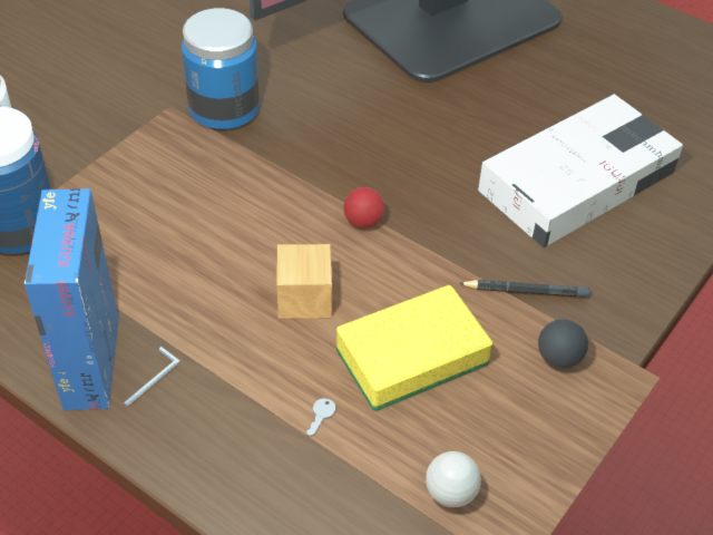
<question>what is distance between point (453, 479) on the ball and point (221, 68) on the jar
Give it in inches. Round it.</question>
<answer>19 inches</answer>
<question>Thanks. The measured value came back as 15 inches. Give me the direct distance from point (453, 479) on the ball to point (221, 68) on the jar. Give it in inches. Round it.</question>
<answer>15 inches</answer>
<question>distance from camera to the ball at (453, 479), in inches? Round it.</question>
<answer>26 inches</answer>
